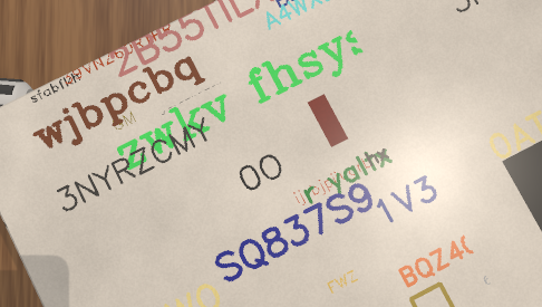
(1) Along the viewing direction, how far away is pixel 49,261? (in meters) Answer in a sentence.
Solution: The camera is separated from pixel 49,261 by 0.162 m.
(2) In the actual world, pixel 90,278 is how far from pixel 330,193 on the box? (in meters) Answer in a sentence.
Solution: From pixel 330,193 on the box to pixel 90,278 it is 0.086 m.
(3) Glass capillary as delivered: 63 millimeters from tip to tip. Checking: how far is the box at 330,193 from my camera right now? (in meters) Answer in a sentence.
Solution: The camera is separated from the box at 330,193 by 0.172 m.
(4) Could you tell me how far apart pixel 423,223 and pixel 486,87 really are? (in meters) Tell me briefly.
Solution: Straight-line distance, pixel 423,223 to pixel 486,87: 0.053 m.
